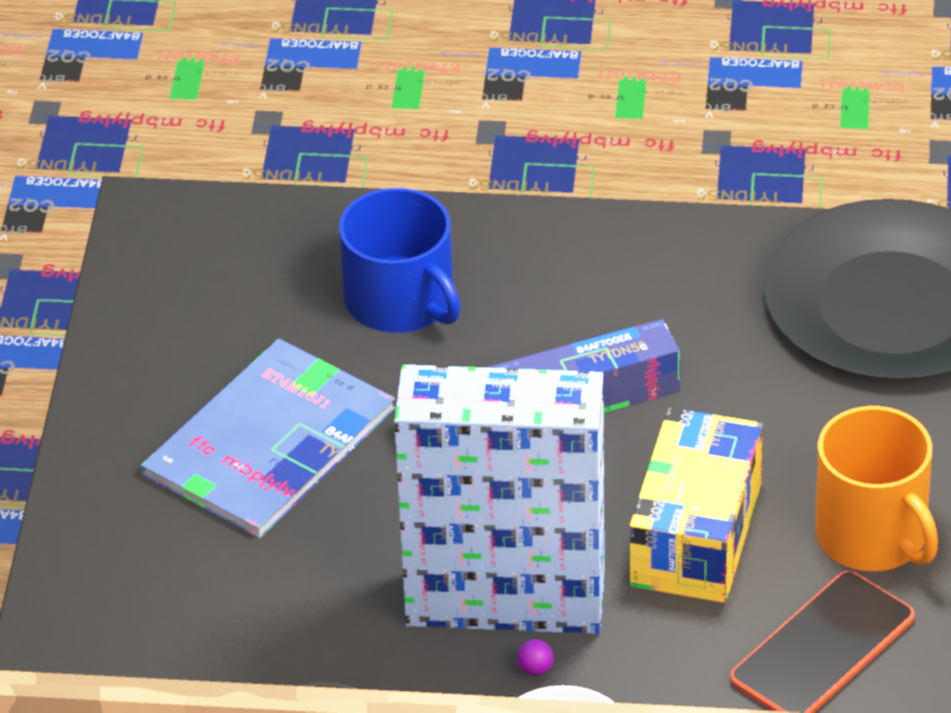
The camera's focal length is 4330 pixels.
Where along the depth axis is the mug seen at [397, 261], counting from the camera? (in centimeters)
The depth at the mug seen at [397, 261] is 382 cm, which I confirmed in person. 382 cm
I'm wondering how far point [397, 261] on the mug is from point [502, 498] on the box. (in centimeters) 38 cm
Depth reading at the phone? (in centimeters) 359 cm
